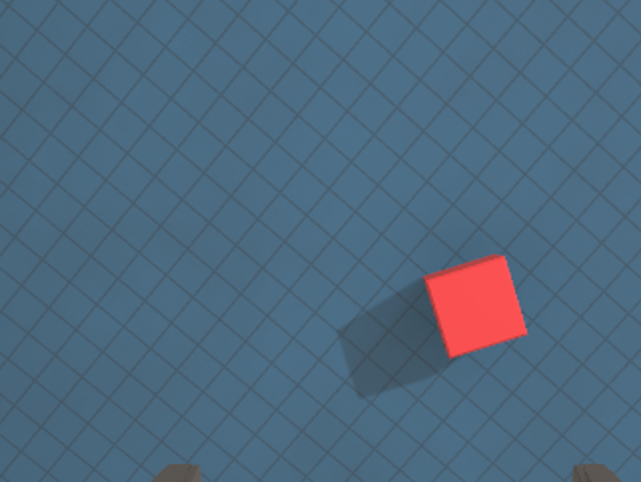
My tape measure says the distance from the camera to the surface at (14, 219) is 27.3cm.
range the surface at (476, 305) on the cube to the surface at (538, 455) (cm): 7.7
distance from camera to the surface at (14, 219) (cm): 27.3
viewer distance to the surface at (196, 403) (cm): 26.4
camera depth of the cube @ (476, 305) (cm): 22.1
